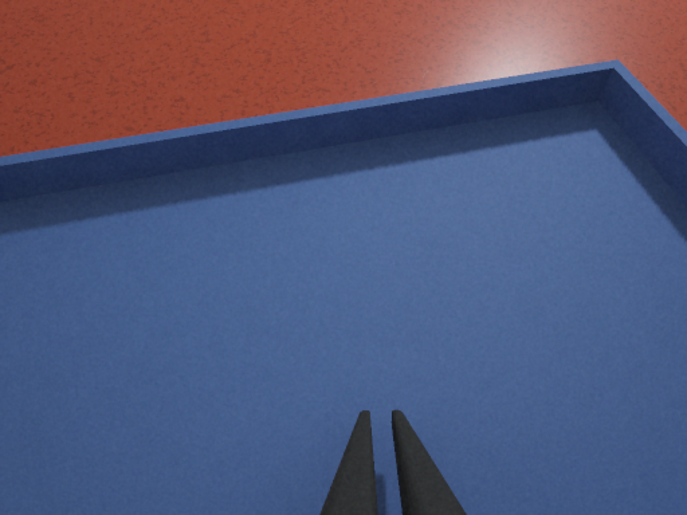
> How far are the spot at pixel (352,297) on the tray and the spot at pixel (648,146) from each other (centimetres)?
About 14.4 cm.
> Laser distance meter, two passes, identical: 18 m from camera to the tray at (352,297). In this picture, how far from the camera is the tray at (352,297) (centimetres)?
Roughly 17.7 cm. The 18 m figure must have the wrong number or unit.
